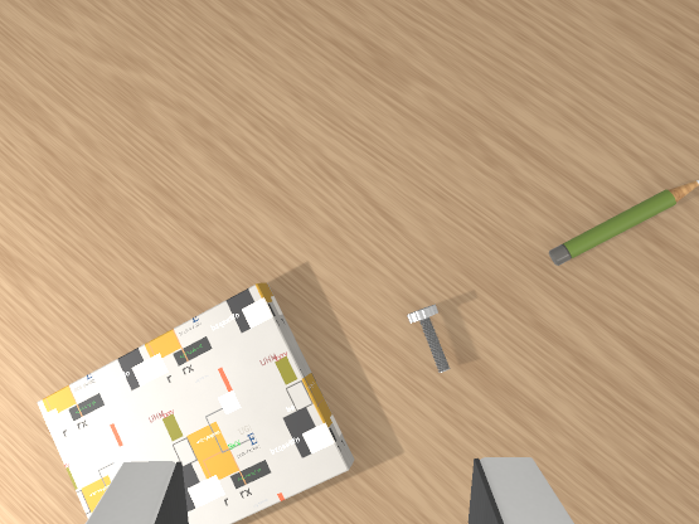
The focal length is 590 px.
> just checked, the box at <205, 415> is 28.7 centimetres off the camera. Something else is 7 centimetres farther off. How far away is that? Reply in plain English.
That comes to 35.7 centimetres.
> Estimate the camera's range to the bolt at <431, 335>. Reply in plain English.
Depth: 27.6 centimetres.
